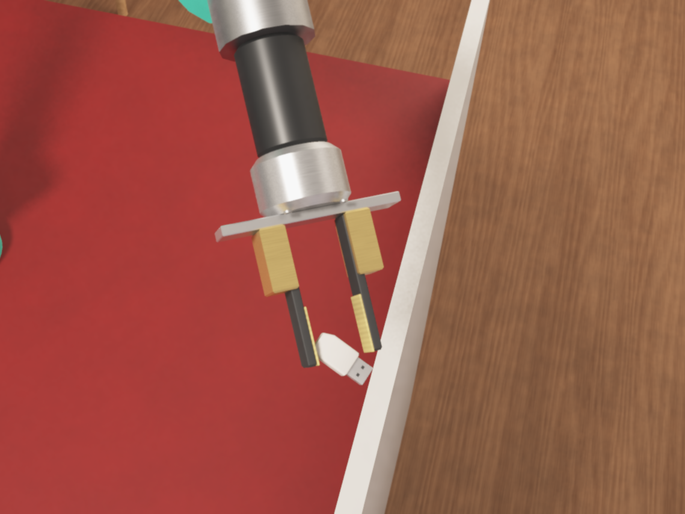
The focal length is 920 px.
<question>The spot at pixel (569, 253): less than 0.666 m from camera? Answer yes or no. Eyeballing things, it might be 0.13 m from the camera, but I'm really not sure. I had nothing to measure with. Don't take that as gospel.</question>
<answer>no</answer>
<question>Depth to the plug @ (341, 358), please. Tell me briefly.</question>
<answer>About 0.531 m.</answer>
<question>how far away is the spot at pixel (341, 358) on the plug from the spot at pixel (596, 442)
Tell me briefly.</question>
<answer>They're about 1.485 m apart.</answer>
